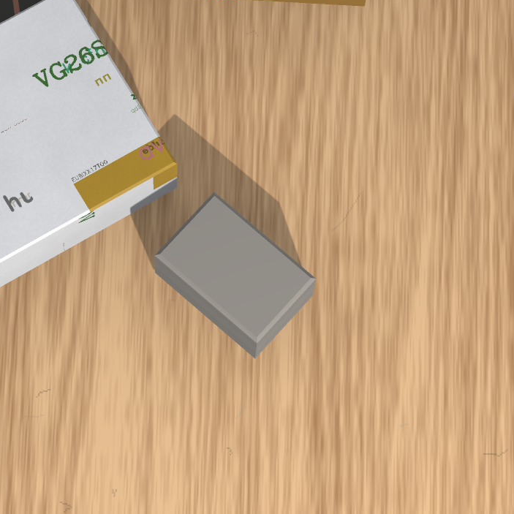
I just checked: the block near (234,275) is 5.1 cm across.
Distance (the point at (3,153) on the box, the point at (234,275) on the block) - 9.3 cm
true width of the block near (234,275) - 5.1 cm
